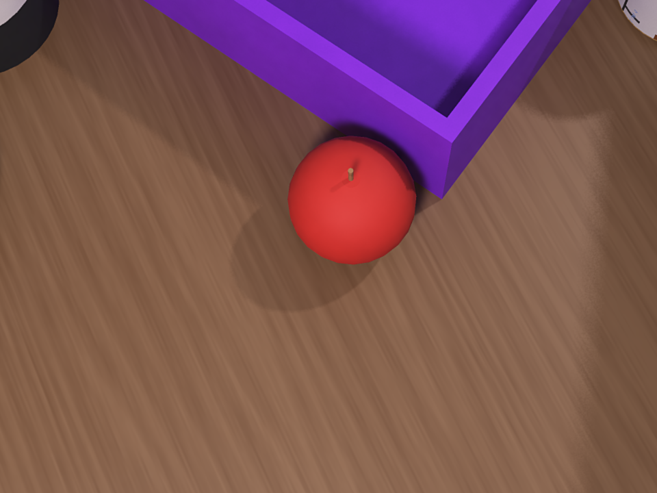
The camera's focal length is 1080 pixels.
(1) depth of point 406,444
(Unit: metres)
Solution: I'd say 0.535 m.
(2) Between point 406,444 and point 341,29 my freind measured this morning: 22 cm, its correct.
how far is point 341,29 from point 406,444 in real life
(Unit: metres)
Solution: Straight line: 0.22 m.
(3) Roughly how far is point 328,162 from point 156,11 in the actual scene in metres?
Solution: I get 0.155 m.
